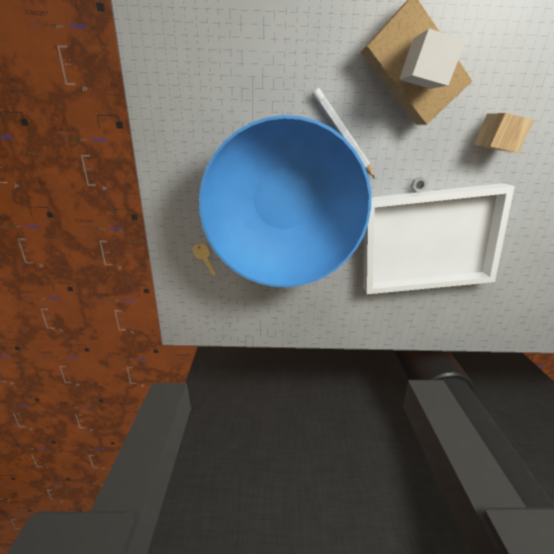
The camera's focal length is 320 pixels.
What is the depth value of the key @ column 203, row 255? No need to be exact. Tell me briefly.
About 0.45m.
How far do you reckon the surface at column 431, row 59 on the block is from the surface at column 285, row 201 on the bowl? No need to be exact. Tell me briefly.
~0.21m
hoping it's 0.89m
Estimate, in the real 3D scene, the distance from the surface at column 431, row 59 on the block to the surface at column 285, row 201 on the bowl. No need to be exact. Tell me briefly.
Just about 0.21m.
